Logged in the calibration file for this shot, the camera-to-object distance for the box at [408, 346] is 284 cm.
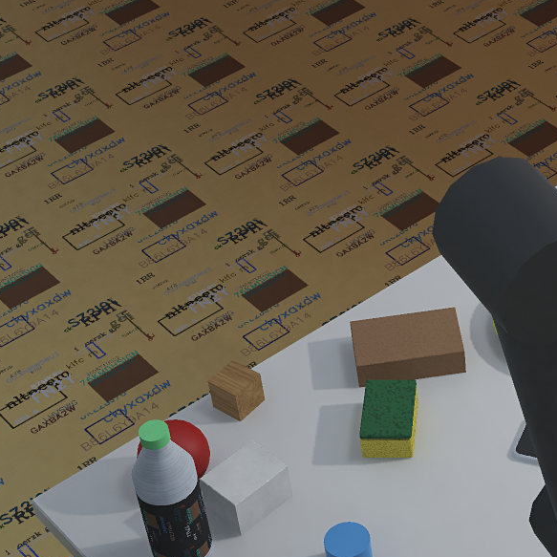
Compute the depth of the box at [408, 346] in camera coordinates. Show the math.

Distance ~ 284.0 cm, as given
There's nothing to calculate: the depth is 284.0 cm.
